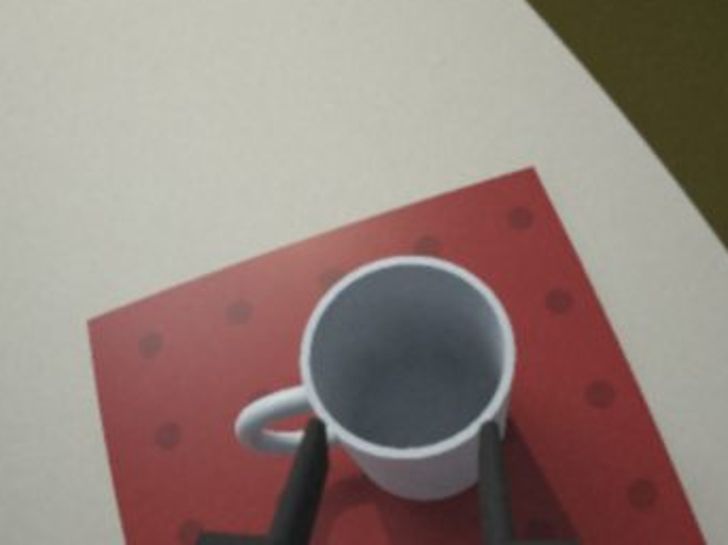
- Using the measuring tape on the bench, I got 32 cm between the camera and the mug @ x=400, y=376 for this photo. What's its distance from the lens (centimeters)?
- 32 cm
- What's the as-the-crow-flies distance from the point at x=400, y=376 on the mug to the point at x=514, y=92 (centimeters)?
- 18.6 cm
